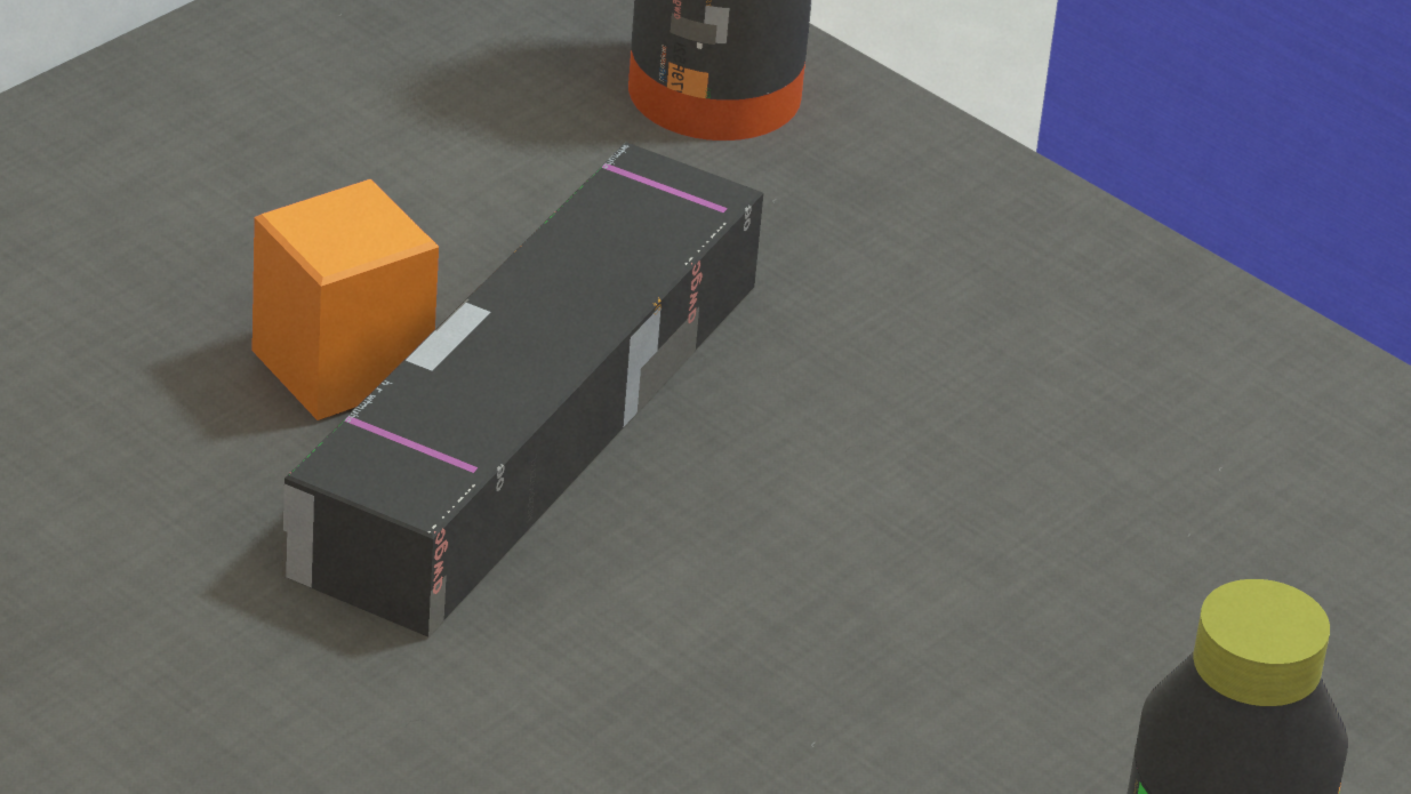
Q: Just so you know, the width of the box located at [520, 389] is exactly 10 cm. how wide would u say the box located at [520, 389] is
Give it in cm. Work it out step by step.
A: Real size = 10.0 cm (given)
Answer: 10.0 cm
